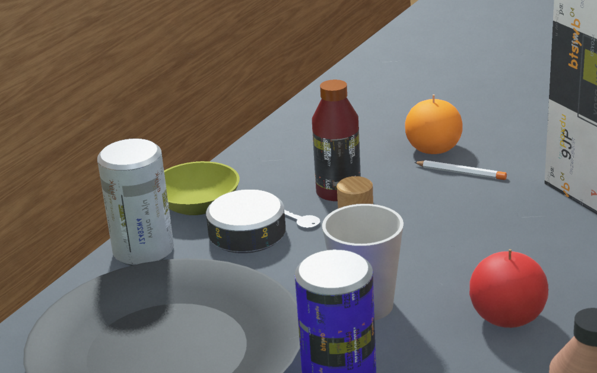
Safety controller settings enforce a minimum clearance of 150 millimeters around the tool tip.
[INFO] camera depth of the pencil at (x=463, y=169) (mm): 1346
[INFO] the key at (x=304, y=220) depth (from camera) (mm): 1270
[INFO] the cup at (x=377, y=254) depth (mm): 1057
